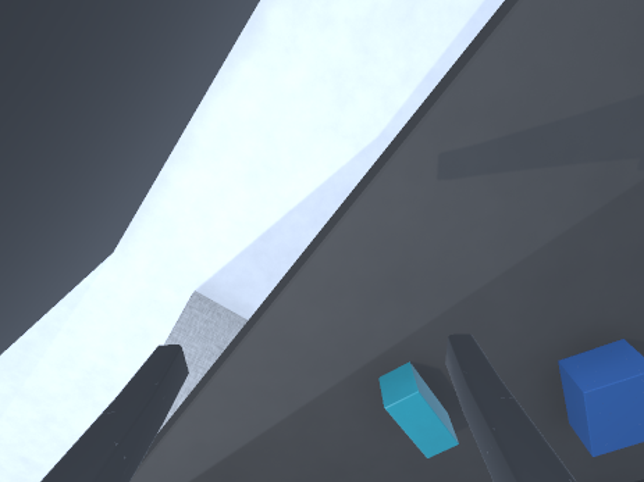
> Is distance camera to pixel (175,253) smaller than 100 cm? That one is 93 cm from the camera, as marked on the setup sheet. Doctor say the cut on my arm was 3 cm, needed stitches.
Yes.
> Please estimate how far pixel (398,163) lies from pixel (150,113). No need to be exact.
~44 cm.
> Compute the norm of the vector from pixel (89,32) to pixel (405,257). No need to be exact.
~27 cm.
